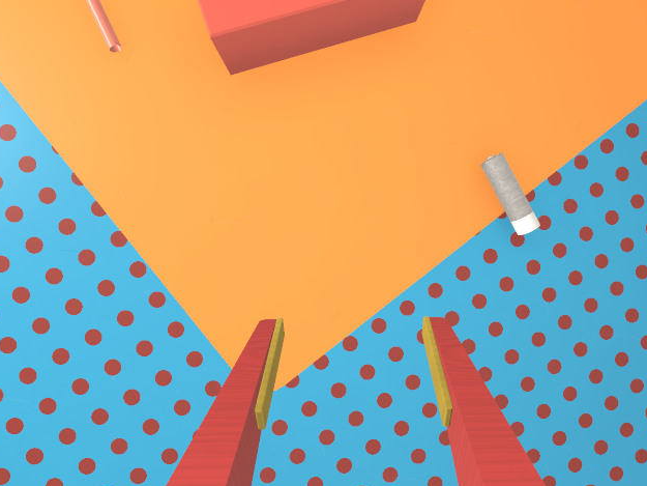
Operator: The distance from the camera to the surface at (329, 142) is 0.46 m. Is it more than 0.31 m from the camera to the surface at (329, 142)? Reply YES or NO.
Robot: YES
